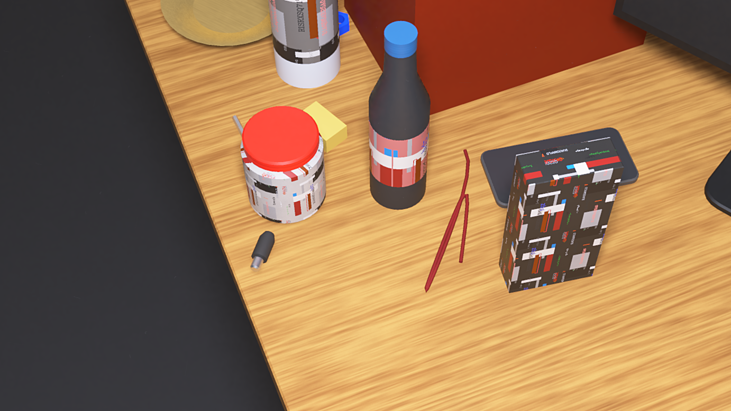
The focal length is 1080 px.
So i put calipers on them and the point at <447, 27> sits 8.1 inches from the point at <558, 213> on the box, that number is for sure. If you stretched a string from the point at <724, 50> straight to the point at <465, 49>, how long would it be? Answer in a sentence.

The segment joining the point at <724, 50> and the point at <465, 49> has a length of 8.6 inches.

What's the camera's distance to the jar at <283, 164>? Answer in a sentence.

The distance from the camera to the jar at <283, 164> is 34.1 inches.

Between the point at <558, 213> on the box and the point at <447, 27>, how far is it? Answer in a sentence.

Measured in 3D, the distance from the point at <558, 213> on the box to the point at <447, 27> is 8.1 inches.

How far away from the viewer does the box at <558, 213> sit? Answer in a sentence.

Seen from the camera, the box at <558, 213> lies at a depth of 31.8 inches.

